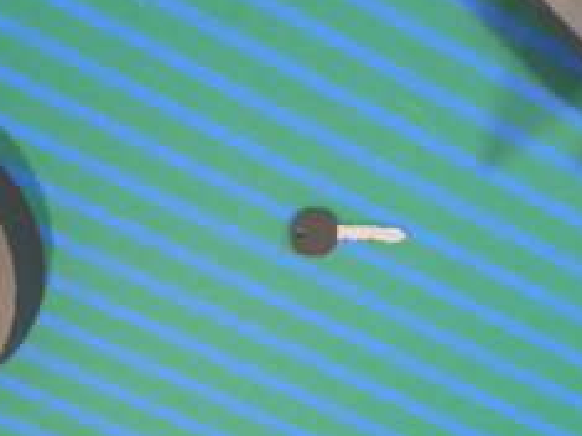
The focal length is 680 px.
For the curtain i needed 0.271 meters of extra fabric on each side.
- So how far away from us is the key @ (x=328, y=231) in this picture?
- Roughly 0.257 meters.
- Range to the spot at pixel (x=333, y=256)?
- 0.261 meters or so.
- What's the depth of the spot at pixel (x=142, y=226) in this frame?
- The spot at pixel (x=142, y=226) sits about 0.265 meters away.
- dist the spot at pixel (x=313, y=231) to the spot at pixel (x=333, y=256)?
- Just about 0.013 meters.
